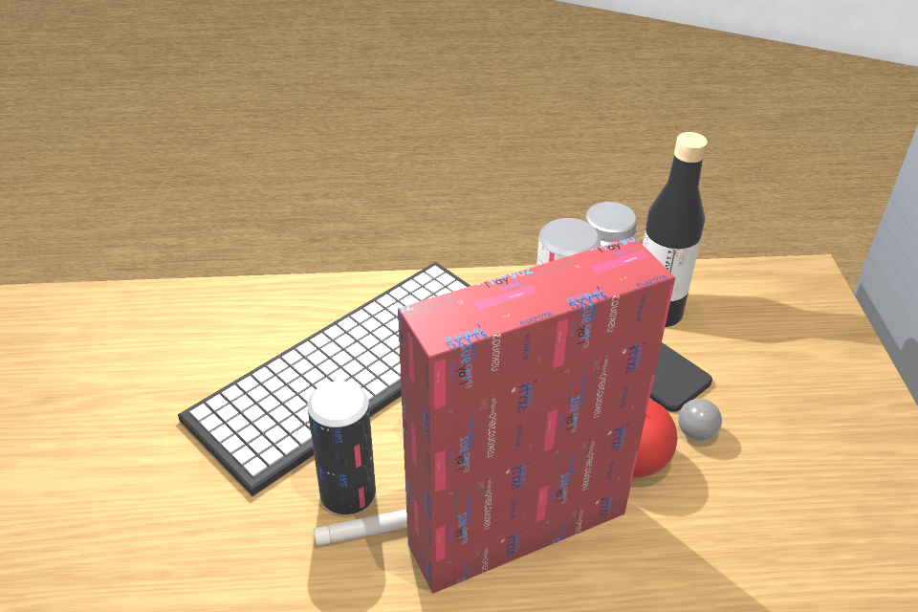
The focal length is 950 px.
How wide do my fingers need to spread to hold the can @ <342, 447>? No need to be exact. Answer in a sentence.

My estimate is 5 centimetres.

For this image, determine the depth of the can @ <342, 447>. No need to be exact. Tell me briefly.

Looks like 82 centimetres.

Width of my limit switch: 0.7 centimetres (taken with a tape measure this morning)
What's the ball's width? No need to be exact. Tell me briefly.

Around 4 centimetres across.

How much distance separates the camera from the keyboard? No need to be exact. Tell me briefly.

Around 99 centimetres.

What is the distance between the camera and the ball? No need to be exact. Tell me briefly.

Looks like 93 centimetres.

